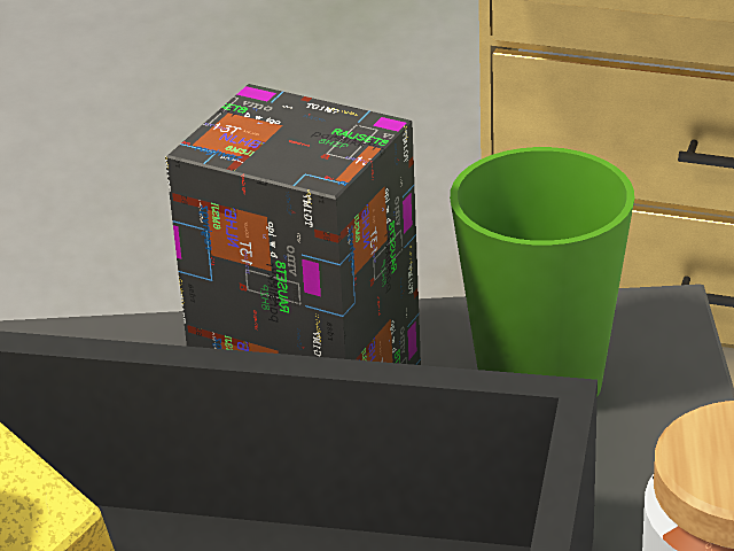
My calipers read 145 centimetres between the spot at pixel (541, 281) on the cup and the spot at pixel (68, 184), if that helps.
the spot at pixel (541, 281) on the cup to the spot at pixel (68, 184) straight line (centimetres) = 145
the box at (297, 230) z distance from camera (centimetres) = 59
